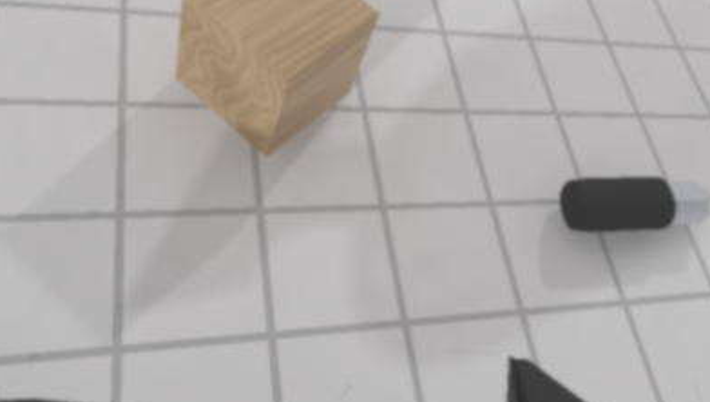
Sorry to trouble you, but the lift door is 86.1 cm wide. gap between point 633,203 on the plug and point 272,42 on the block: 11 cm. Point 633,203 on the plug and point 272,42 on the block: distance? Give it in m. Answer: 0.11
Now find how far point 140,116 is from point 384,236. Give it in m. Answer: 0.071
